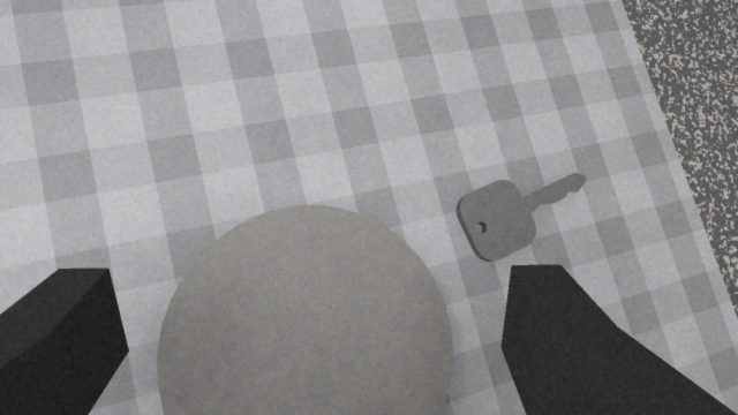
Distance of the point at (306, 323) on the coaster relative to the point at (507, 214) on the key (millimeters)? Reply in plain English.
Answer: About 79 millimetres, straight-line.
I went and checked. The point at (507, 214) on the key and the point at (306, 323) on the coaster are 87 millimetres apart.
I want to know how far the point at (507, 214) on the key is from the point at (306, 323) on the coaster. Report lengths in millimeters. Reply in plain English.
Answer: That's given as 87 millimetres.
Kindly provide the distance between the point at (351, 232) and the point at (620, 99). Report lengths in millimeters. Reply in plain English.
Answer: It comes to 141 millimetres.
